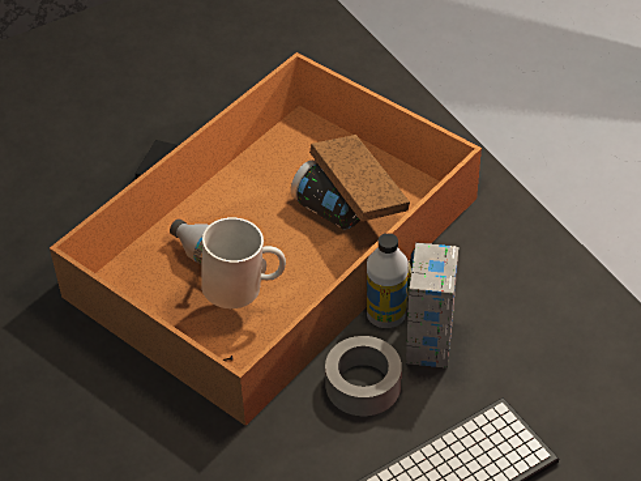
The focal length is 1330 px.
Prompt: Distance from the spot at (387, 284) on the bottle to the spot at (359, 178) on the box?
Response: 0.23 metres

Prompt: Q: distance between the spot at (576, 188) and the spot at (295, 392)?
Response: 1.34 metres

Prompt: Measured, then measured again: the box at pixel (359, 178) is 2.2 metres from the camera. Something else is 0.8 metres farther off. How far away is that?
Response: 3 metres

